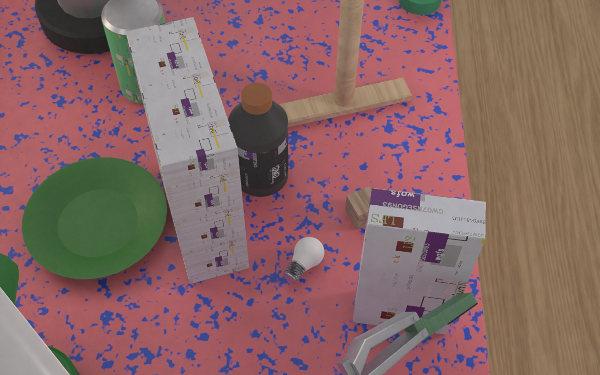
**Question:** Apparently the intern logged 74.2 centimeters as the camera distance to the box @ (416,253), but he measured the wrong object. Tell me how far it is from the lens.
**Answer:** 64 centimeters

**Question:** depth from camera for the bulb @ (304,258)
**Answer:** 77.9 centimeters

